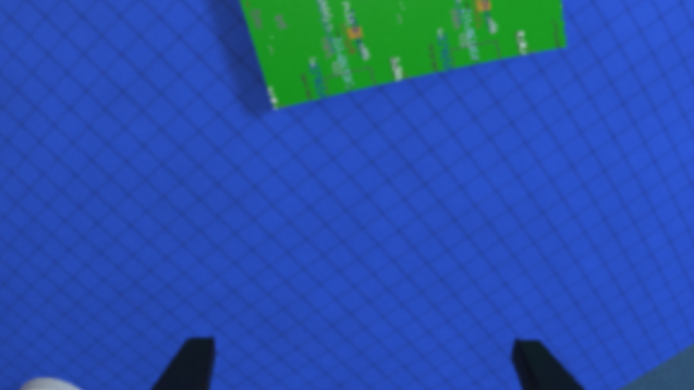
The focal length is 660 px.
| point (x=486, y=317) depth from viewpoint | 21.9 inches |
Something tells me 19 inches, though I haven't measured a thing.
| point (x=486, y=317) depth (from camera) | 21.9 inches |
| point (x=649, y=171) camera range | 19.4 inches |
